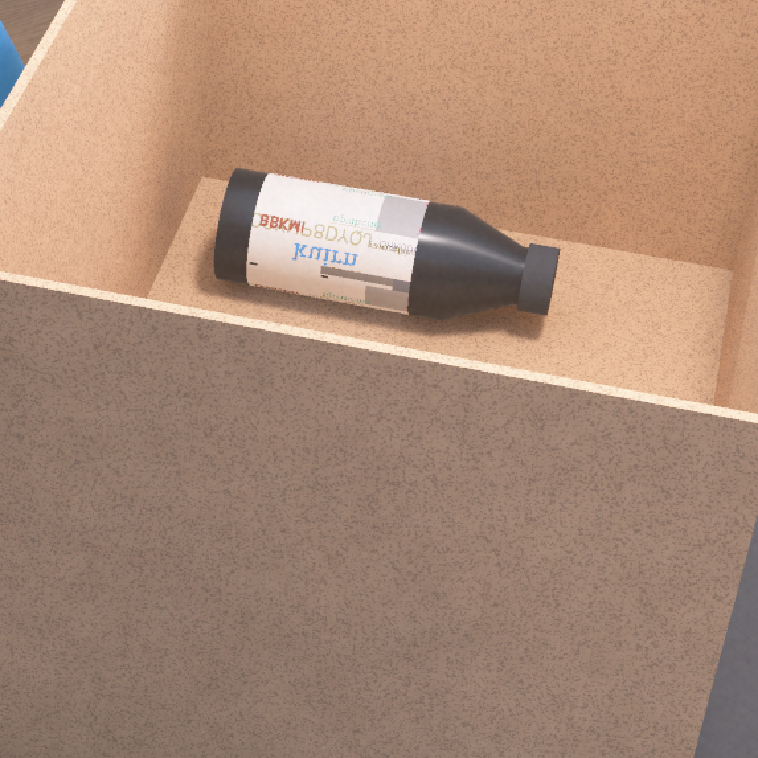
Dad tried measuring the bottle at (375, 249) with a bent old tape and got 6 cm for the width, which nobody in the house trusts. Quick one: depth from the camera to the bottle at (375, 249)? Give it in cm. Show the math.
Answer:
Physical size ≈ 4.9 cm
Opposite edges: (376, 307), (396, 196)
Apparent size = √((396 − 376)² + (307 − 196)²) = 113 px
Focal length ≈ 2340 px
Distance from the camera = focal length × physical size ÷ apparent size = 2340 × 4.9 ÷ 113 = 101.5 cm
